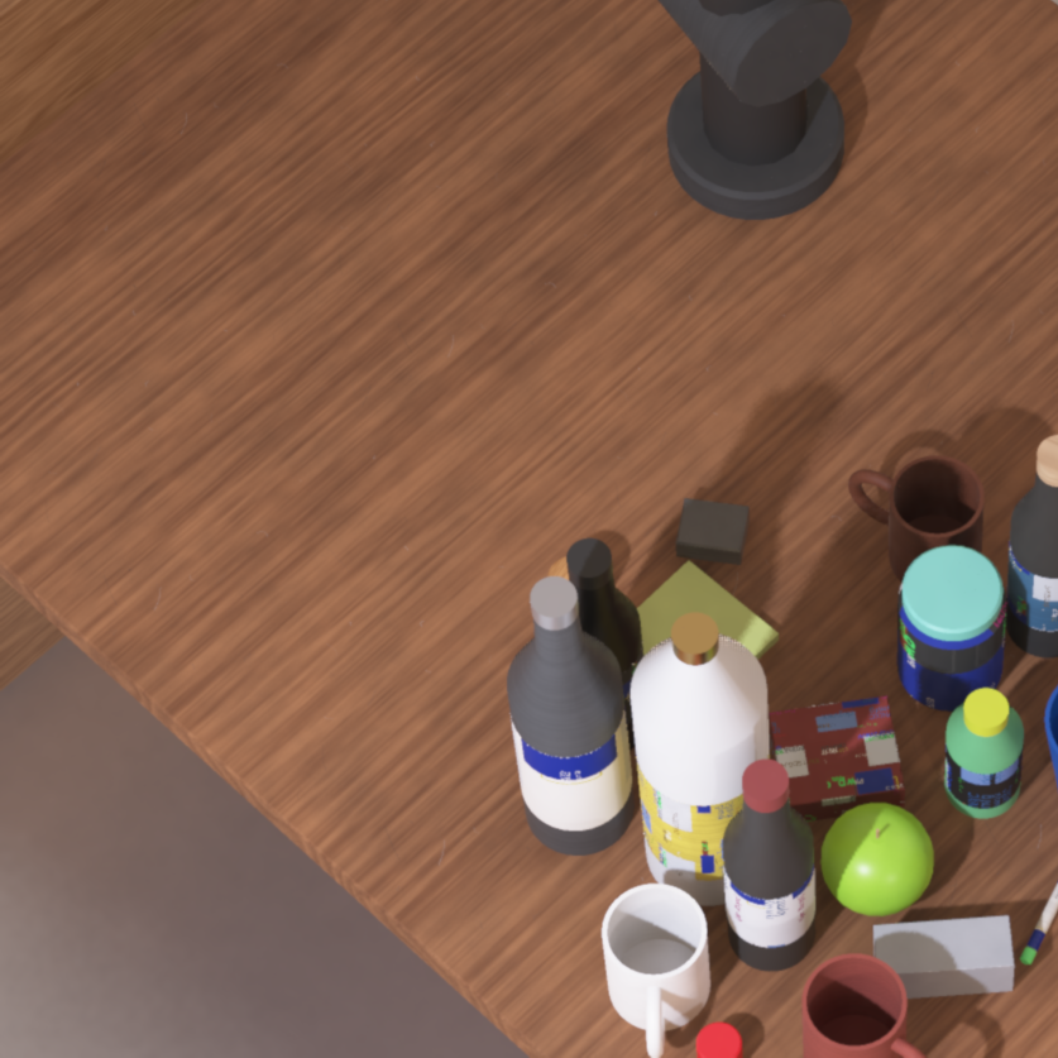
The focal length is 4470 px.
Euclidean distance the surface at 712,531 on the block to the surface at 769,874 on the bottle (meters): 0.35
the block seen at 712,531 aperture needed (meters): 0.05
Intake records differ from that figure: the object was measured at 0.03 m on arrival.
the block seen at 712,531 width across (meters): 0.03
